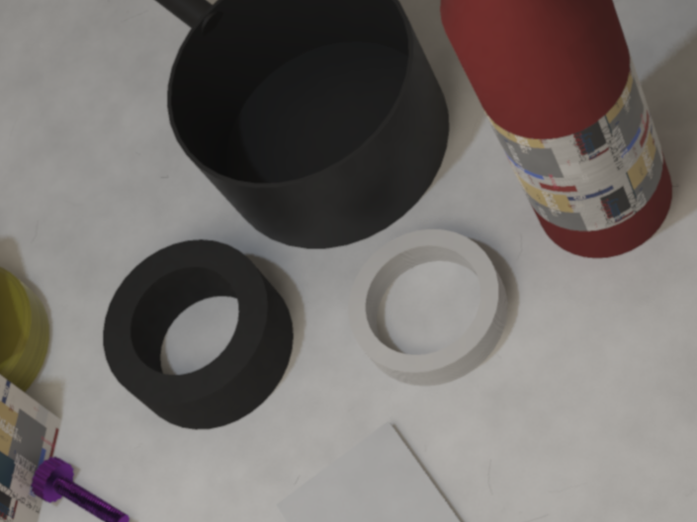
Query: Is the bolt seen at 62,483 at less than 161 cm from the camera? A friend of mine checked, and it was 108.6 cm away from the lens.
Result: Yes.
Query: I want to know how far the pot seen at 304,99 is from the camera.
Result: 117.5 cm.
